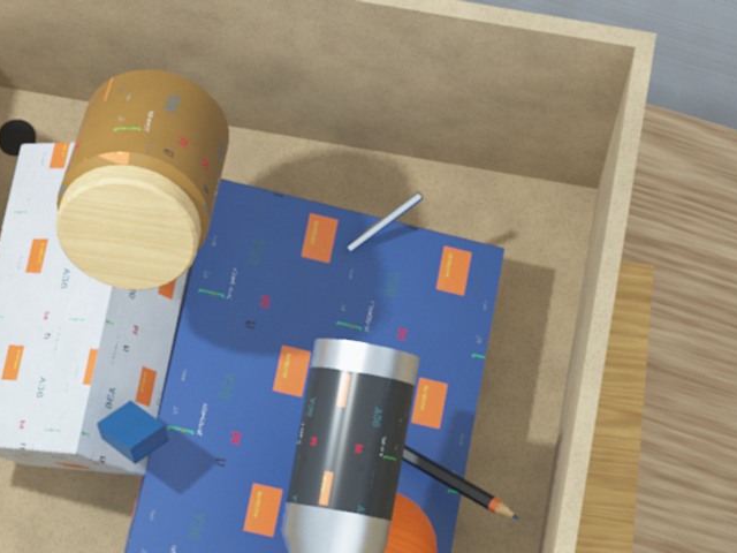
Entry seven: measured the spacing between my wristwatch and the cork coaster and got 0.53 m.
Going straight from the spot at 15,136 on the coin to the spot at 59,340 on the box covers 0.214 m.
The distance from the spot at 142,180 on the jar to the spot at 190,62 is 0.21 m.
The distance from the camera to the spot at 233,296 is 1.178 m.
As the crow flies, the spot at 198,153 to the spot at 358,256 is 0.172 m.
